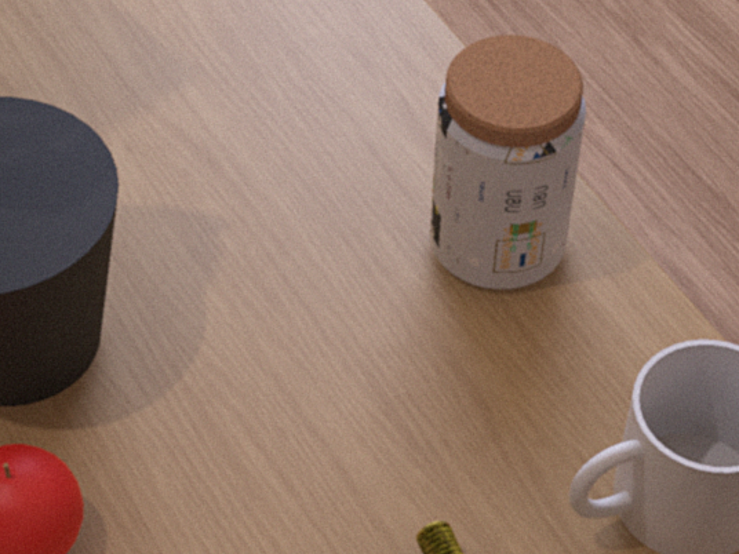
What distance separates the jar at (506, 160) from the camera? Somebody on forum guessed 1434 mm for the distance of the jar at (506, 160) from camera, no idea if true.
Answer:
I'd say 1033 mm.
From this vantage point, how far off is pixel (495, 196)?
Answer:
I'd say 1056 mm.
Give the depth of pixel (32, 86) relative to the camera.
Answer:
I'd estimate 1223 mm.
